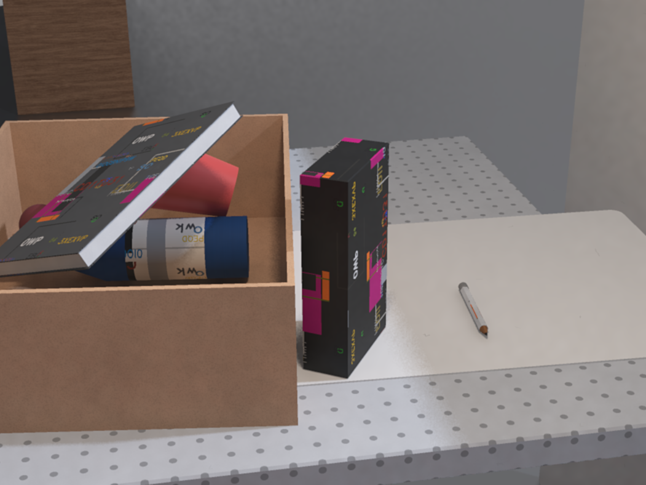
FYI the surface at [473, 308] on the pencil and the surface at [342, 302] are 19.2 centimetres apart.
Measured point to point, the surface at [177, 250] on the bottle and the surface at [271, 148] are 21.9 centimetres apart.
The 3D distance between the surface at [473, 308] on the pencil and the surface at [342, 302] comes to 19.2 centimetres.
